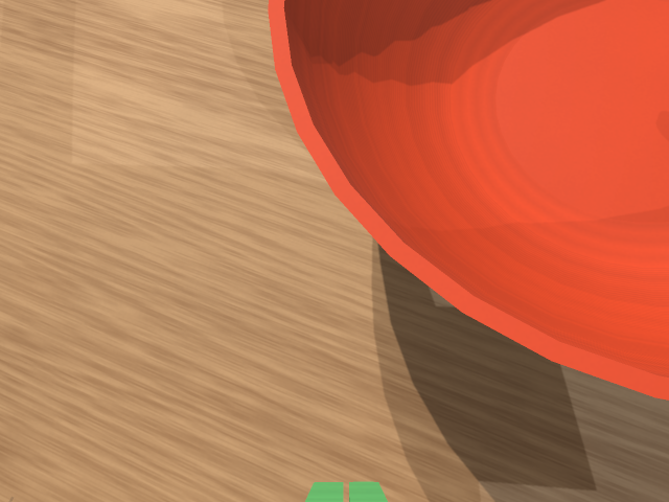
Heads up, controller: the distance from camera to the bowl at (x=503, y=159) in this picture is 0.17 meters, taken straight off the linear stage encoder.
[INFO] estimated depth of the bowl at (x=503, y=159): 0.17 meters.
